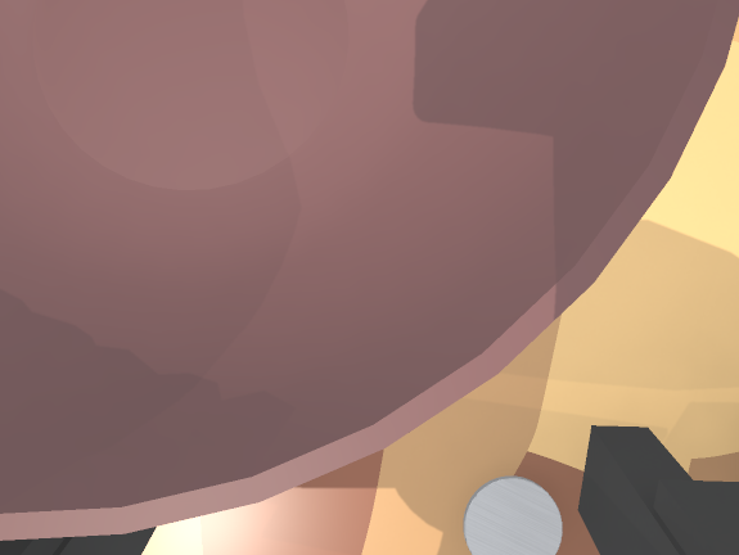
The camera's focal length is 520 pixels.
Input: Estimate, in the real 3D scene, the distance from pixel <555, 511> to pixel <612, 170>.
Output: 8.4 cm
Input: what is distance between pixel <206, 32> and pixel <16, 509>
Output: 10.4 cm
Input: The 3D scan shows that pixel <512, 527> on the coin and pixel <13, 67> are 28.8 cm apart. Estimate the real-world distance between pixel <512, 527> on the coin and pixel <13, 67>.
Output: 28.8 cm
